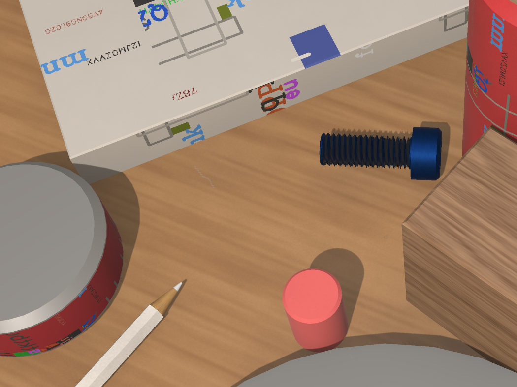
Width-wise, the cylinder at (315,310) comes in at 0.024 m.
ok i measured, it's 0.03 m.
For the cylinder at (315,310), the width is 0.03 m.
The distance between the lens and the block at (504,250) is 0.444 m.
